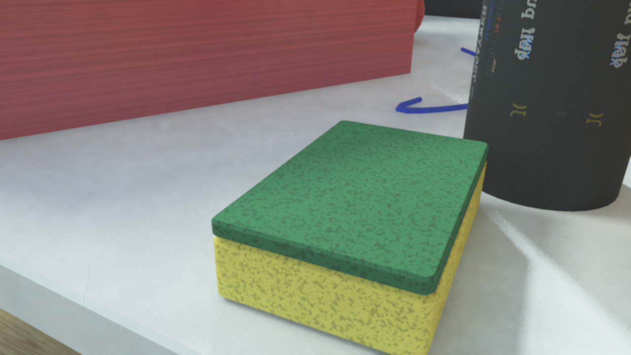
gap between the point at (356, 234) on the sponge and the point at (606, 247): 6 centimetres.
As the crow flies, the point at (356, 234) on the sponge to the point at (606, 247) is 6 centimetres.
